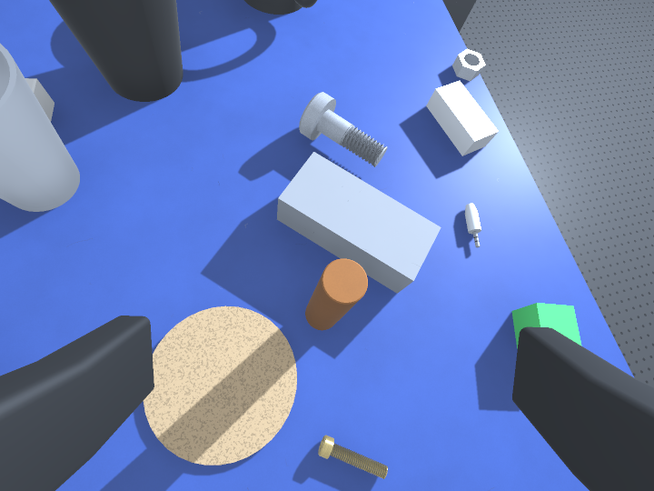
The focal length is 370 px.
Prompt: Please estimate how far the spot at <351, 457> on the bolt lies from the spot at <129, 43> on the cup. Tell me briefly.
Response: approx 311 mm

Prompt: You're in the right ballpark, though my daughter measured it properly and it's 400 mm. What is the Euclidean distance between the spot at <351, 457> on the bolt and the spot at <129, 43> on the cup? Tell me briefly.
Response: 400 mm, as you mentioned.

